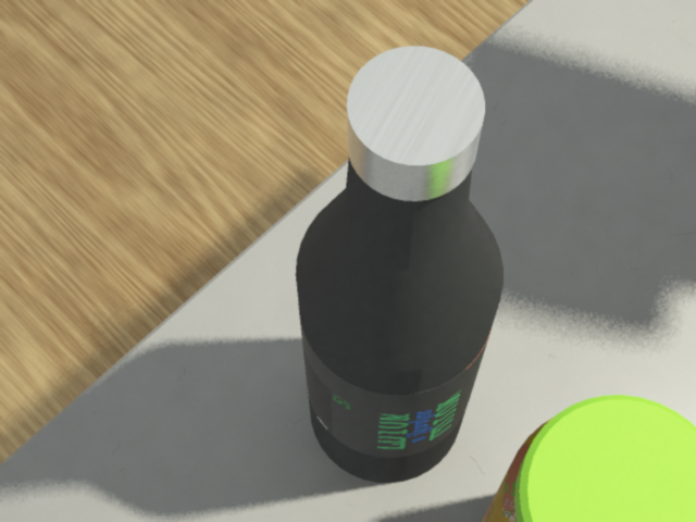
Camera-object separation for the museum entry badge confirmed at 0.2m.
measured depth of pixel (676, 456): 0.336m
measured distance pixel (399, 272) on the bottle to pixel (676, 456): 0.099m
